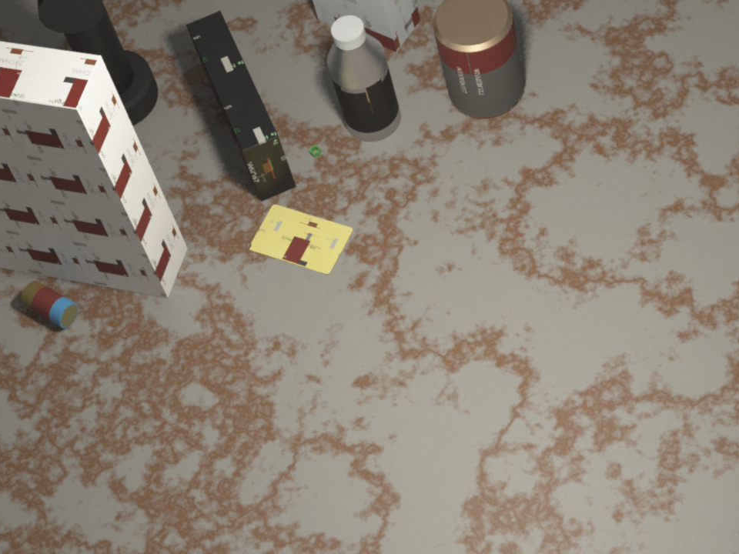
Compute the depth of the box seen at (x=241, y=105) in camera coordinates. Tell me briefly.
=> Close to 1.99 meters.
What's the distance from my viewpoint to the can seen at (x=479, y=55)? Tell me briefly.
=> Roughly 1.95 meters.
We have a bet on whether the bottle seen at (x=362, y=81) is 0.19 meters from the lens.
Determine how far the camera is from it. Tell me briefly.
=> About 1.96 meters.
